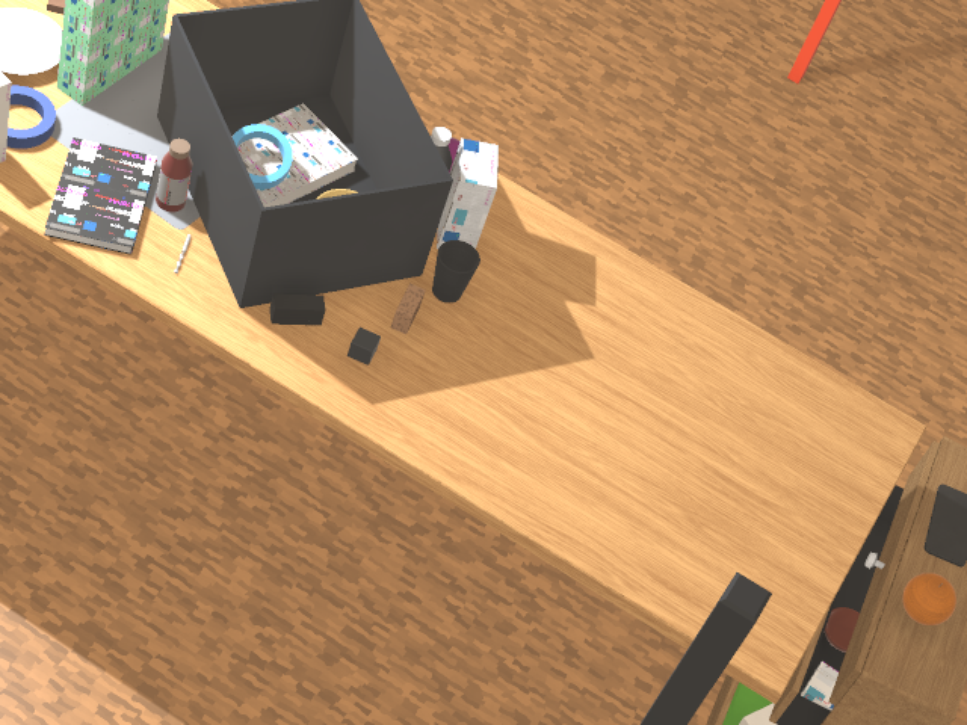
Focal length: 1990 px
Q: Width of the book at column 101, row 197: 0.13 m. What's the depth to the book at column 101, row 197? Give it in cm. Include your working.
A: True span: about 13.0 cm (from the question)
Edge pixels: (58, 184), (144, 207)
Span in the image = sqrt((144 - 58)^2 + (207 - 184)^2) = 89 px
Depth = focal length * true span / span in the image = 1990 * 13.0 / 89 = 290.7 cm
